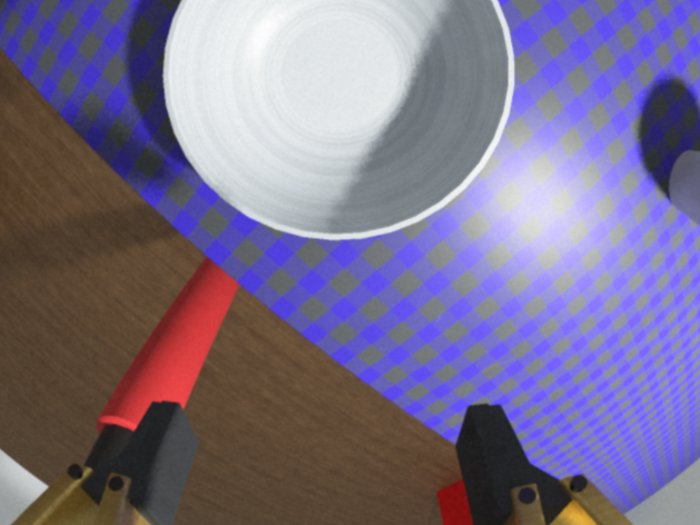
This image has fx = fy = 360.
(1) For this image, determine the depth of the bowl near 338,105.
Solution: Around 20.4 cm.
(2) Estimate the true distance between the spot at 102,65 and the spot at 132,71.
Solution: Around 2.8 cm, point to point.
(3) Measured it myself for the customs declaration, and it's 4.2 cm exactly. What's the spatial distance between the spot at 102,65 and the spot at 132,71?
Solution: I get 4.2 cm.
